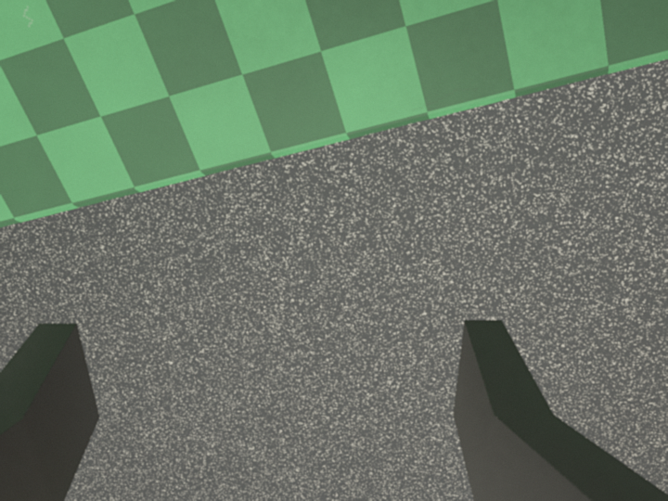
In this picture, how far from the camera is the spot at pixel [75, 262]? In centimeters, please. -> 128.1 cm
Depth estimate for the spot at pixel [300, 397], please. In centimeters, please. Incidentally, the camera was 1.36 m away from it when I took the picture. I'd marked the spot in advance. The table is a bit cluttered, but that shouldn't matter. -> 136 cm
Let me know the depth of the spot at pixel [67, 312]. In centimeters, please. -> 134.8 cm
